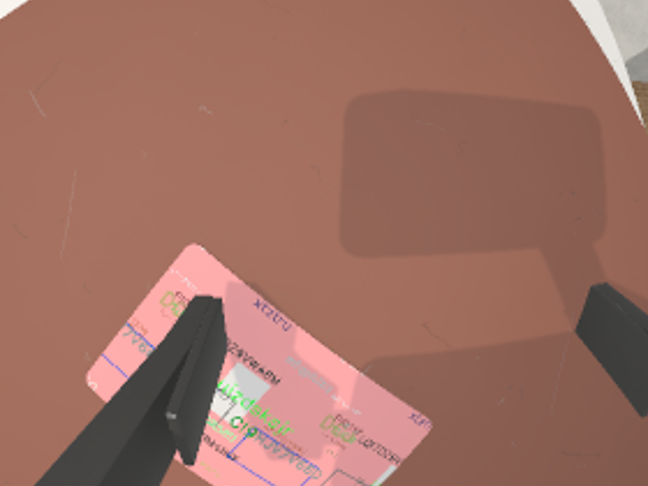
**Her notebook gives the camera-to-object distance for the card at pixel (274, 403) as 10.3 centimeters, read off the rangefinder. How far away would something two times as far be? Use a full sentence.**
That comes to 20.6 centimeters.

